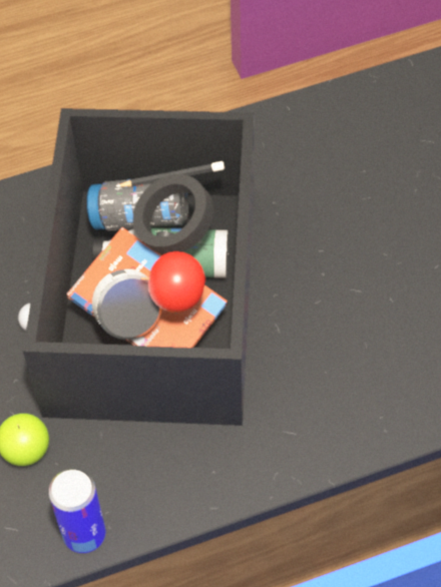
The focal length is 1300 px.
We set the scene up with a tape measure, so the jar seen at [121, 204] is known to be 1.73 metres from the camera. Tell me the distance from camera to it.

1.73 metres

